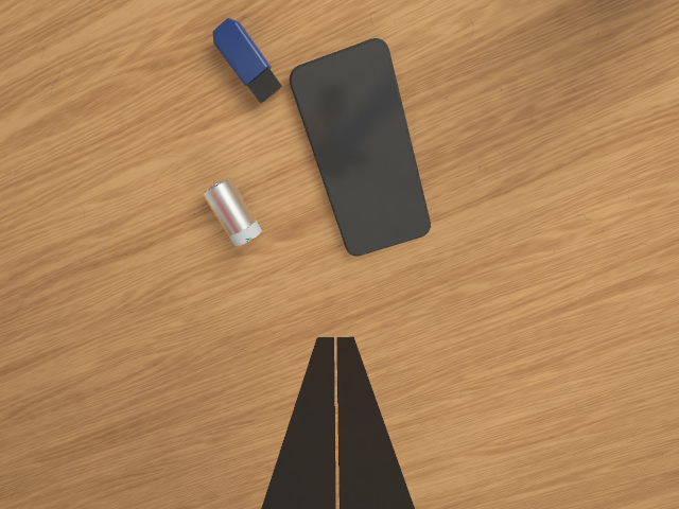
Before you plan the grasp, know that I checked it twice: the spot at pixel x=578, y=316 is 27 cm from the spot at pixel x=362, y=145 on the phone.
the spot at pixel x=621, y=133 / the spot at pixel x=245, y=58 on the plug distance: 29.6 cm.
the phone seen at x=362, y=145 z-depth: 28.8 cm.
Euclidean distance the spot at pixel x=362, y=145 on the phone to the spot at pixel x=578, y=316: 27 cm.
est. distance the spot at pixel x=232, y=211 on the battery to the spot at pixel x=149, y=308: 14.1 cm.
